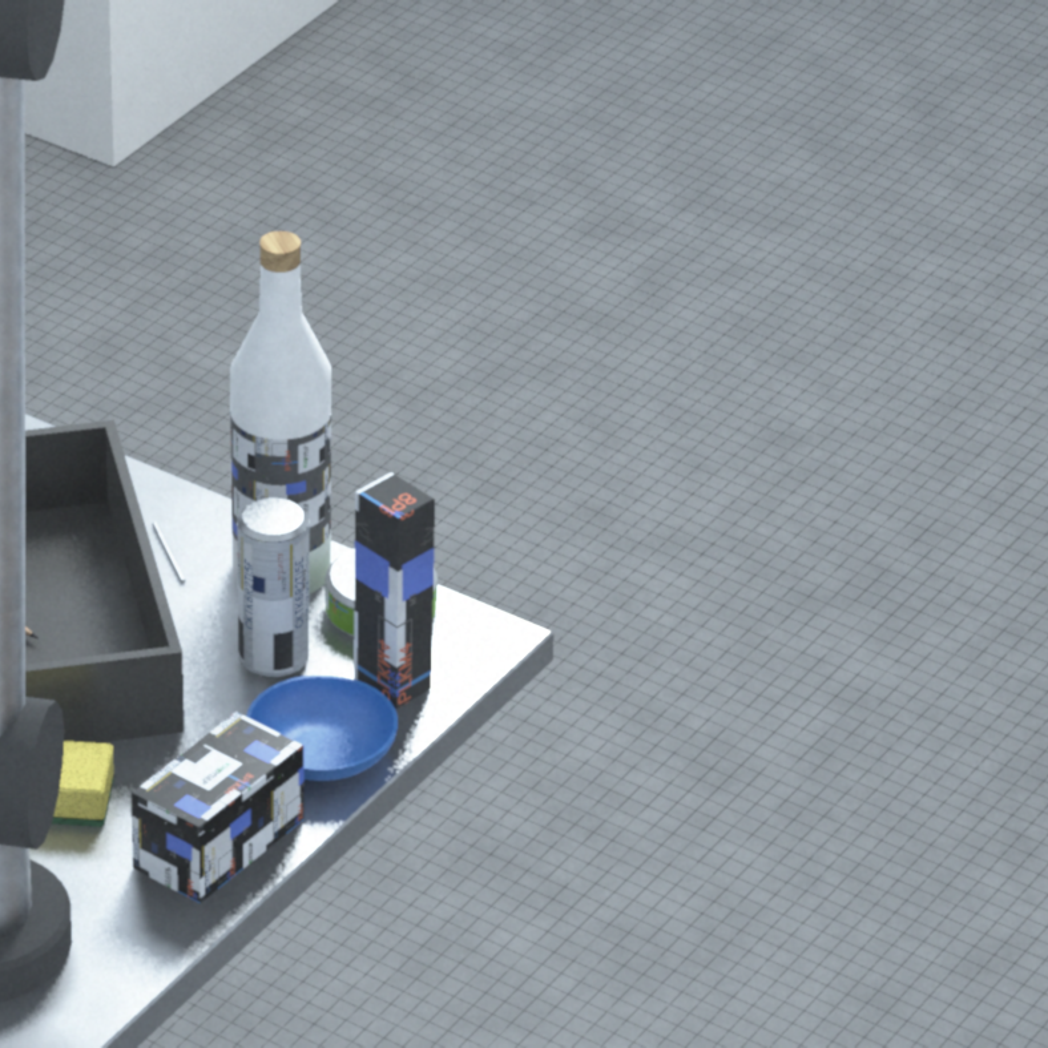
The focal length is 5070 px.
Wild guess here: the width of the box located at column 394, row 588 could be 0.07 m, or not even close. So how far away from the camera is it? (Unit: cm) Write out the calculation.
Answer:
Physical size ≈ 5.8 cm
Endpoints: (354, 589), (432, 591)
Size in the image = √((432 − 354)² + (591 − 589)²) = 78 px
Distance = focal length × physical size ÷ size in the image = 5070 × 5.8 ÷ 78 = 377.0 cm
